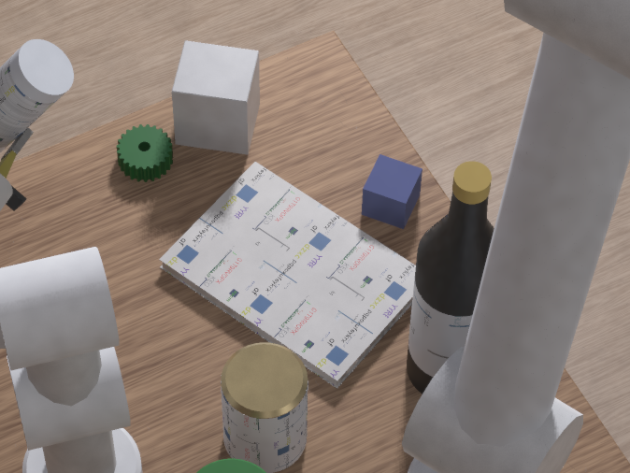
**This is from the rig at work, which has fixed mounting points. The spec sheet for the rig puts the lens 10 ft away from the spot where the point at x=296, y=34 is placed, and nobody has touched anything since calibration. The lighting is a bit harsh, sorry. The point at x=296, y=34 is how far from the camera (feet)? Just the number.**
10

